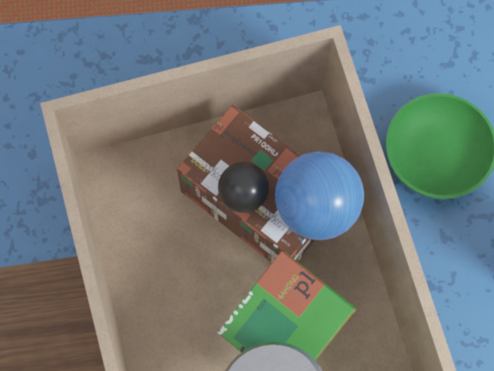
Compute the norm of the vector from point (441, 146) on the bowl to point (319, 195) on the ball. 21cm
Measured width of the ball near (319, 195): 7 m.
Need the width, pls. I think there's been a mix-up: it looks like 7cm, not 7 m.
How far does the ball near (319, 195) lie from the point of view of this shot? 81.5cm
